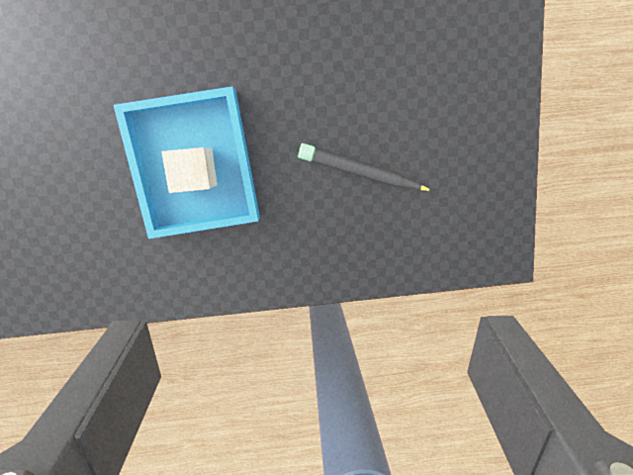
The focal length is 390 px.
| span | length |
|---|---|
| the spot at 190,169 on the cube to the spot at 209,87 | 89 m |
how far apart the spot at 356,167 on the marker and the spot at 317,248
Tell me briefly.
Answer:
About 98mm apart.
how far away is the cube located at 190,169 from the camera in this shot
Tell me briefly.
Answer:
The depth is 360mm.
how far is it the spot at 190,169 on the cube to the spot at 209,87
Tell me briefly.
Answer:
About 89mm, going by the photo. Is 89 m a typo?
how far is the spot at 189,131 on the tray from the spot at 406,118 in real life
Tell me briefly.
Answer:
The distance is about 221mm.
